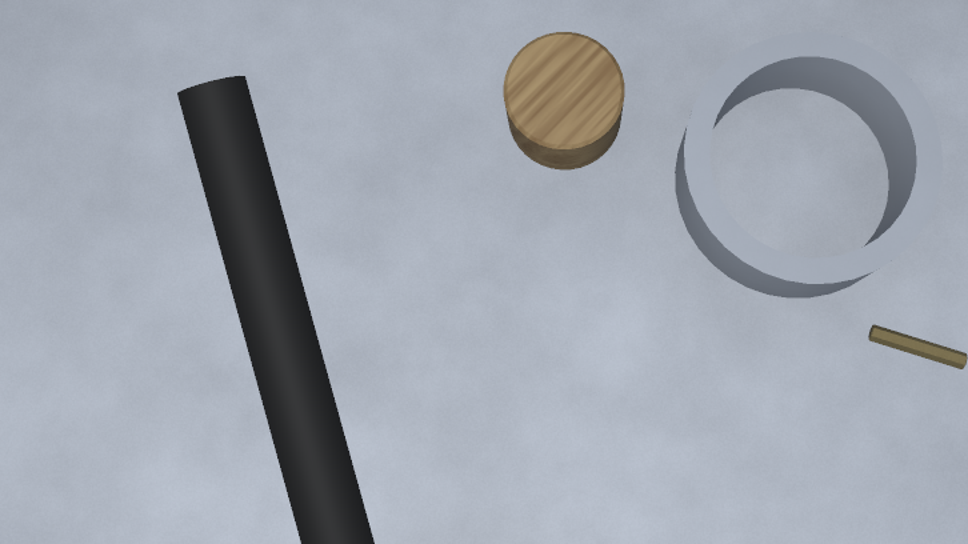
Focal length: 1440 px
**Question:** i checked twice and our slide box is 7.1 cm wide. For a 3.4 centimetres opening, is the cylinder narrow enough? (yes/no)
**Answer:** no

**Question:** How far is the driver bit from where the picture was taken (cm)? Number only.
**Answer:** 55.7

